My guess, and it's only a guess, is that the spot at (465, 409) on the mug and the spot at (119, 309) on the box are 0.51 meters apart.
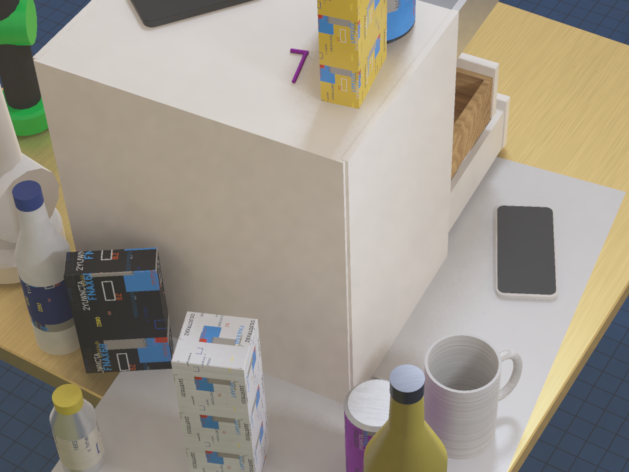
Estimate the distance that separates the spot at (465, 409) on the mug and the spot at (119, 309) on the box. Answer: ~0.39 meters
